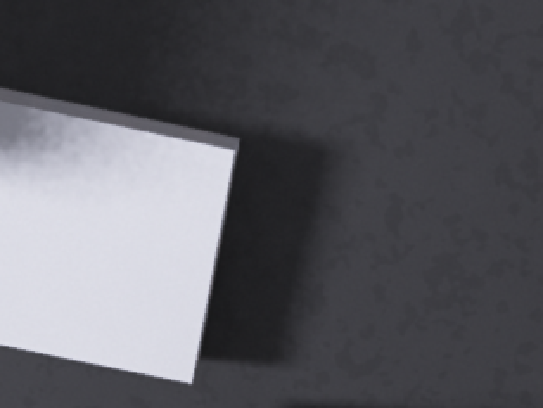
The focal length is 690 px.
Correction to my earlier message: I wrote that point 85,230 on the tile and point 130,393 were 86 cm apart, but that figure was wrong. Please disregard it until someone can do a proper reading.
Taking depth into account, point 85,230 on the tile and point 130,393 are 4 cm apart.
